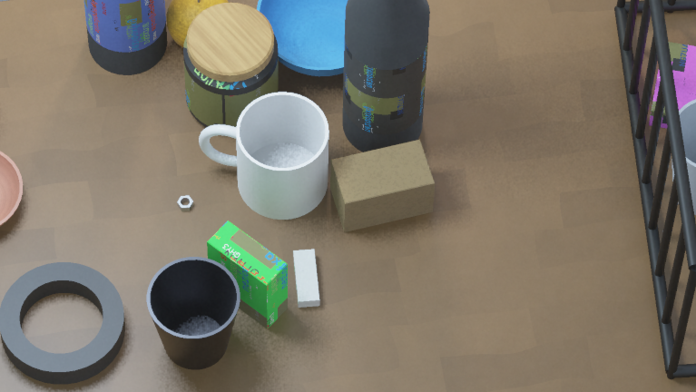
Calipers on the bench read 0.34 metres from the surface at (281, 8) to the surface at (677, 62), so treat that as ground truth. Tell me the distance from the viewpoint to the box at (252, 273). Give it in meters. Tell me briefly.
2.52 metres from the camera.

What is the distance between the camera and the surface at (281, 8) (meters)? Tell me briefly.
2.72 metres from the camera.

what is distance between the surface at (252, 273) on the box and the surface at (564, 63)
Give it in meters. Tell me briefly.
It comes to 0.37 metres.

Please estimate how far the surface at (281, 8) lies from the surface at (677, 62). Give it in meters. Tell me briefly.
It's 0.34 metres.

